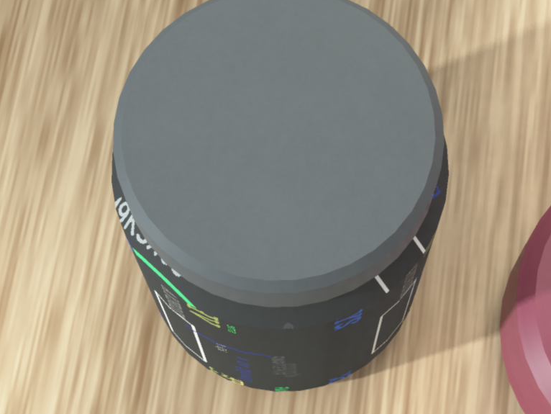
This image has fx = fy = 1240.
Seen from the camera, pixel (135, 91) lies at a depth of 10 inches.
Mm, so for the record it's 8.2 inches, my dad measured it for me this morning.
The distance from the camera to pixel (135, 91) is 8.2 inches.
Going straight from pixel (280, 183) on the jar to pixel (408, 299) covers 2.1 inches.
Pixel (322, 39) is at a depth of 8.3 inches.
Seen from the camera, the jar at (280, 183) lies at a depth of 8 inches.
